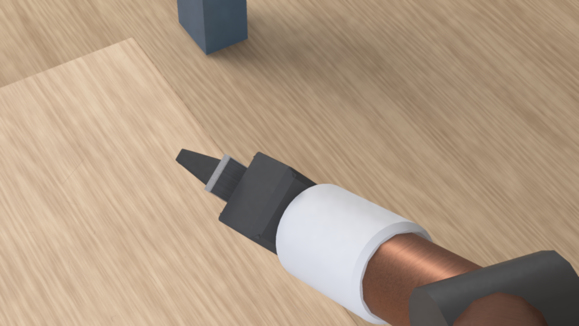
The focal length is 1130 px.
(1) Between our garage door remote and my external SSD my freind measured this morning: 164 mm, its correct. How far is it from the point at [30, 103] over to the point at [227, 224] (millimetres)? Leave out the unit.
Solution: 482
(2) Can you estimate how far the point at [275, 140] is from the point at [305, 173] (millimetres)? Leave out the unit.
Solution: 96
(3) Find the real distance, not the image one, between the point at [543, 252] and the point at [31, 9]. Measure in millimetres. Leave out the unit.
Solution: 1937
